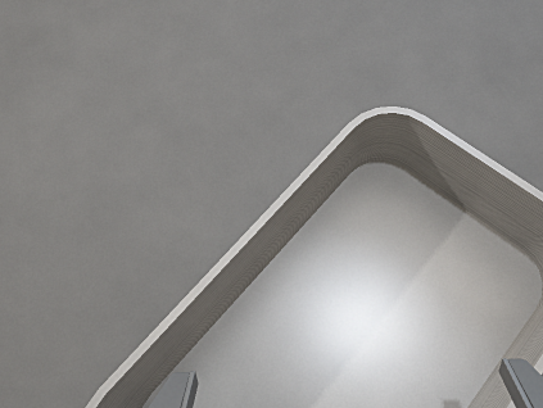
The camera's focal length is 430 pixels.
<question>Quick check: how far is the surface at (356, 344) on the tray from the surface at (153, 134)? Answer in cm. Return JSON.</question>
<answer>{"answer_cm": 14.5}</answer>
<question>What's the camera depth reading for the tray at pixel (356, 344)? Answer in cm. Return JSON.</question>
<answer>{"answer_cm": 17.4}</answer>
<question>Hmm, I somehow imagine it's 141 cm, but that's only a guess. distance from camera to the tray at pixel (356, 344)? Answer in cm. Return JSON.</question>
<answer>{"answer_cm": 17.4}</answer>
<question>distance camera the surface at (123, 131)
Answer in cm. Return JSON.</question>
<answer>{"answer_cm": 23.6}</answer>
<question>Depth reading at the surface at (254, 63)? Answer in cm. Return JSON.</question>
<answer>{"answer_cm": 24.3}</answer>
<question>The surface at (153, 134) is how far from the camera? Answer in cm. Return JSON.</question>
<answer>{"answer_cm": 23.3}</answer>
